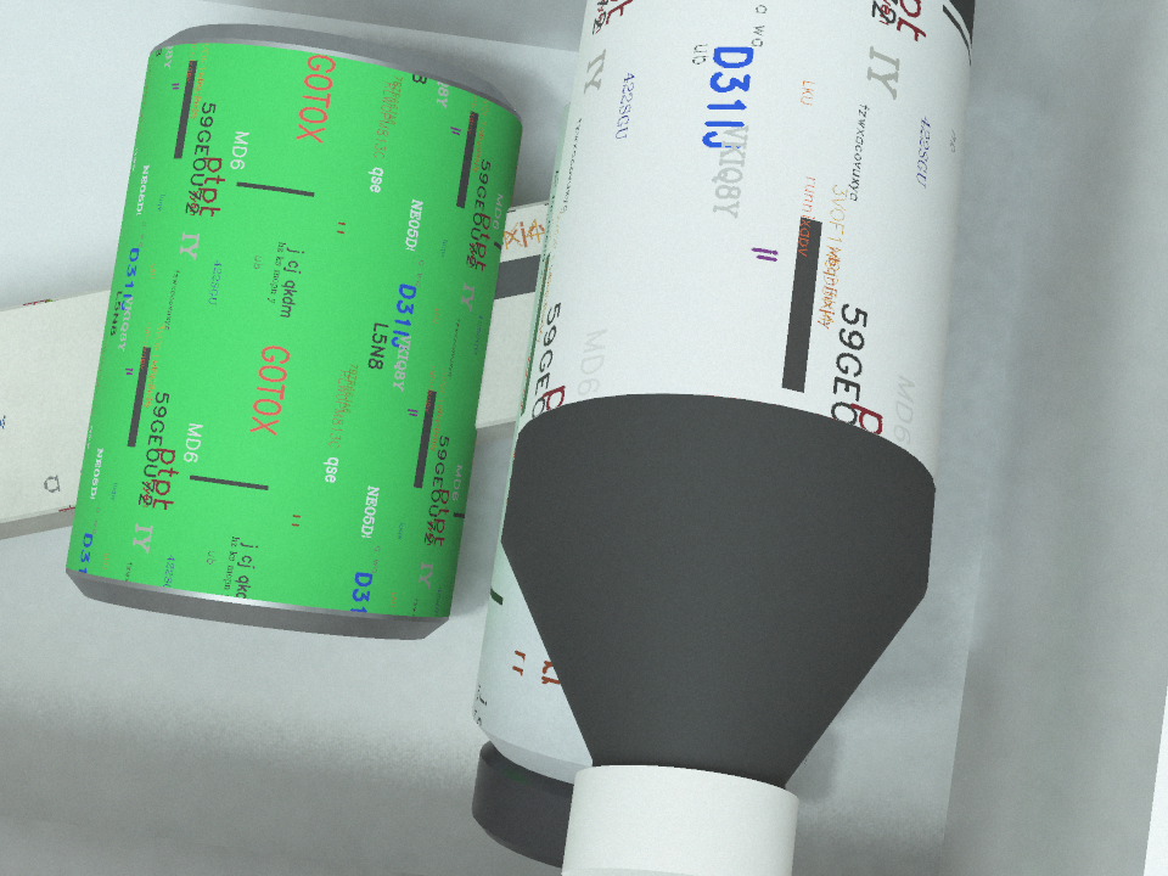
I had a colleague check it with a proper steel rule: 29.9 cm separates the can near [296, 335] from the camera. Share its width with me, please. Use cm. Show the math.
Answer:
Depth = 29.9 cm (your figure)
Edge pixels: (109, 302), (485, 360)
Span in the image = sqrt((485 - 109)^2 + (360 - 302)^2) = 380 px
Focal length ≈ 1960 px
True span = depth * span in the image / focal length = 29.9 * 380 / 1960 = 5.8 cm
